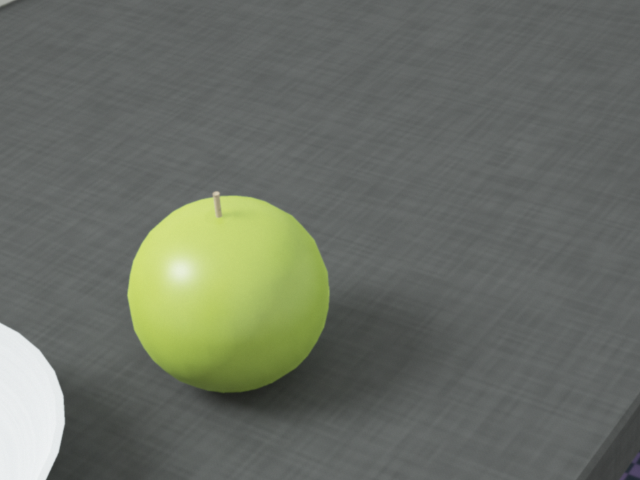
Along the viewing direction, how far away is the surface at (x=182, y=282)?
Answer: Approx. 55.5 cm
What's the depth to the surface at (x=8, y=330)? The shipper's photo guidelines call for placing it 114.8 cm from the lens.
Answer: Approx. 58 cm
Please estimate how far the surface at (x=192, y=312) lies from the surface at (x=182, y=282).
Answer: Approx. 1.2 cm
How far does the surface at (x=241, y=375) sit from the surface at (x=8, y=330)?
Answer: Approx. 9.3 cm
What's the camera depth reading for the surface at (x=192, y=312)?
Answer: Approx. 55.4 cm
